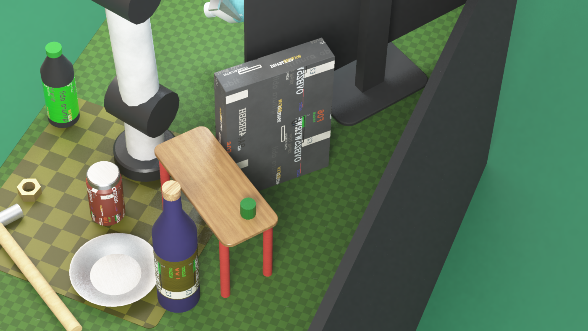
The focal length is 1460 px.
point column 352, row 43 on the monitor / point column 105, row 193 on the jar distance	1.9ft
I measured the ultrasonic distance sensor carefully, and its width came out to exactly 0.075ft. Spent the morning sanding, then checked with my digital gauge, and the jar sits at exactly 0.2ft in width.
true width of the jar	0.2ft
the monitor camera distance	8.9ft
